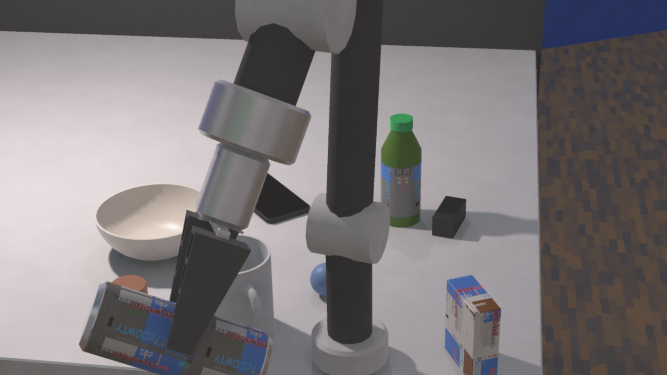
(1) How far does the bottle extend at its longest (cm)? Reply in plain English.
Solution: About 15.3 cm, I think.
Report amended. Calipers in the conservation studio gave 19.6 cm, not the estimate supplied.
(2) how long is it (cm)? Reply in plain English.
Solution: 19.6 cm.
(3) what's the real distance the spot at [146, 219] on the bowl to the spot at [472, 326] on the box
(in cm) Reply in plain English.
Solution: 67 cm
